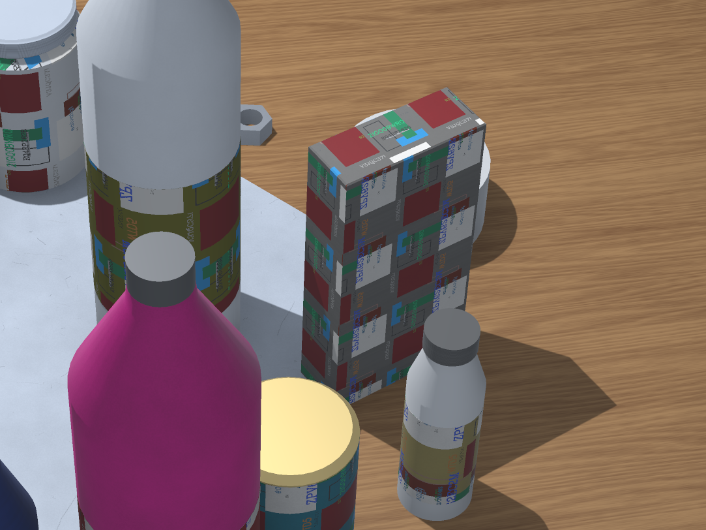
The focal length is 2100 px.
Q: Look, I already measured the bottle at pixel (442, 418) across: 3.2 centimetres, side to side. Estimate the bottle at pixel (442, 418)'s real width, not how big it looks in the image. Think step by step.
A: True span = 3.2 cm, as given
Answer: 3.2 cm
